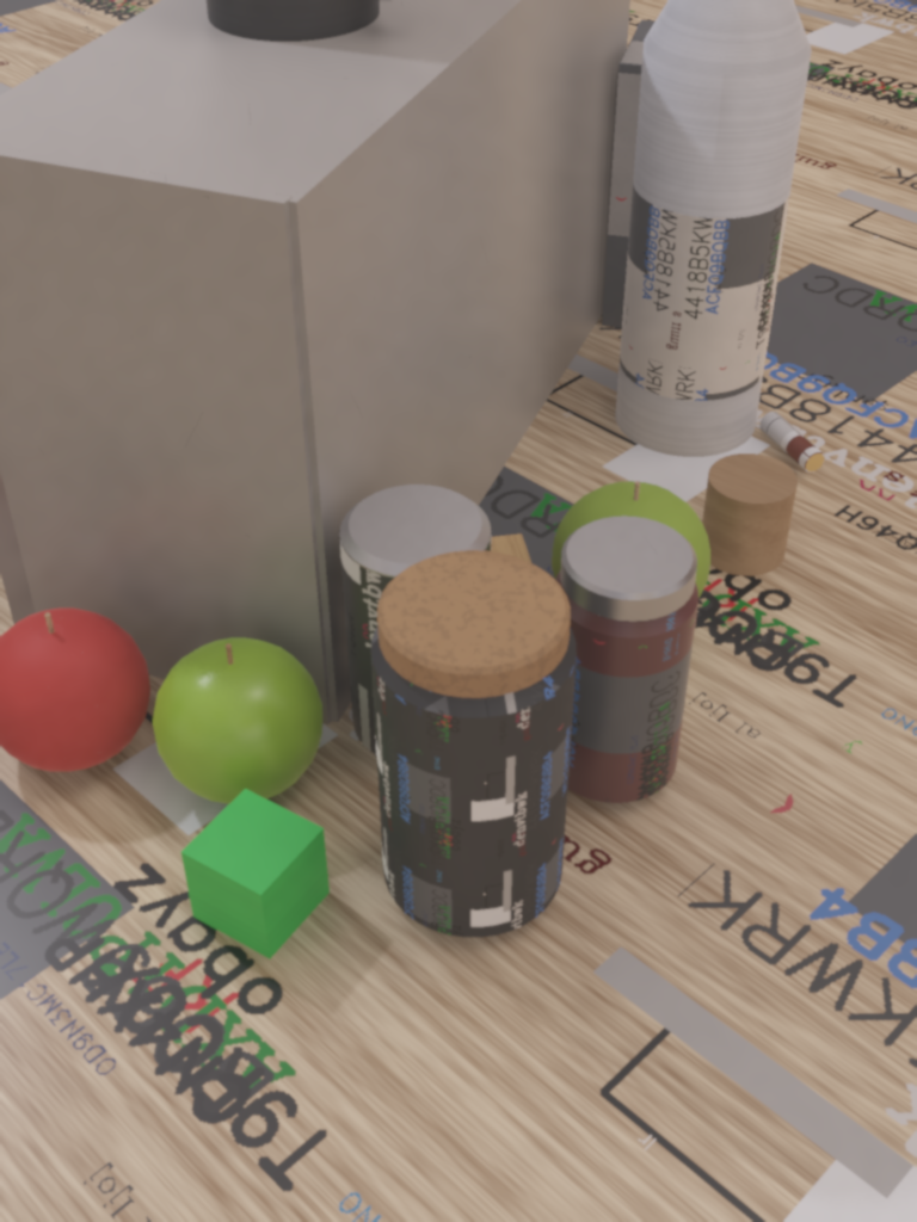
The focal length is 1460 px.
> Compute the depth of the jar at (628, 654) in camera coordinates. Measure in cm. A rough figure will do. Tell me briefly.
That's 61cm.
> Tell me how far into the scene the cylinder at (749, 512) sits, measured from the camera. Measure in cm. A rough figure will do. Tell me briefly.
I'd estimate 77cm.
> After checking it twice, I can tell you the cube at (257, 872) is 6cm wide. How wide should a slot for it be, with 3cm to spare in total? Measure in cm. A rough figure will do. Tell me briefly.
It works out to 9cm.
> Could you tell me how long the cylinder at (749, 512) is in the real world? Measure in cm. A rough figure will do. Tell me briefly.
It's 7cm long.
